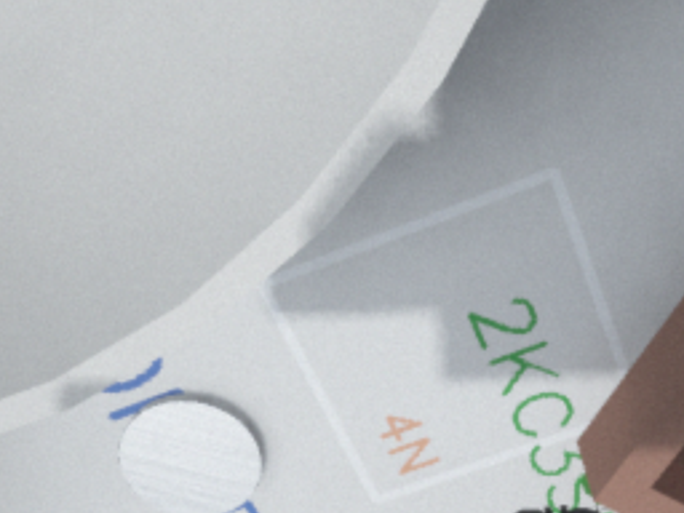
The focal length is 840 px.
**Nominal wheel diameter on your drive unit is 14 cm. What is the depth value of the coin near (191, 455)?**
Approximately 12.9 cm

